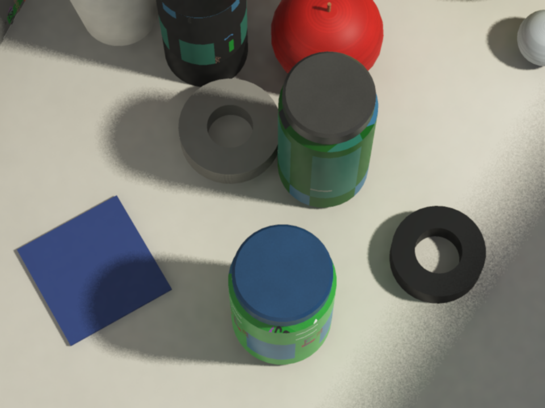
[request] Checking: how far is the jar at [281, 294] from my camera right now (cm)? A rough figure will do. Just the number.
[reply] 95
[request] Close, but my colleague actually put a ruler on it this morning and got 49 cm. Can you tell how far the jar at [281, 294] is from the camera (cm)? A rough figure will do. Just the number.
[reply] 49
